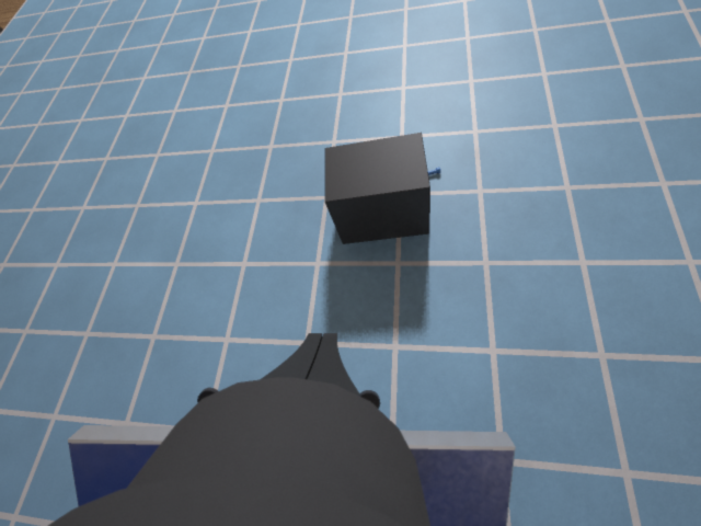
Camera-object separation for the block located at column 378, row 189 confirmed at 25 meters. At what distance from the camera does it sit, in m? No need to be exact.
It looks closer to 0.22 meters, so I'd double-check that 25 meters.
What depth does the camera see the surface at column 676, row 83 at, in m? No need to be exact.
about 0.28 meters
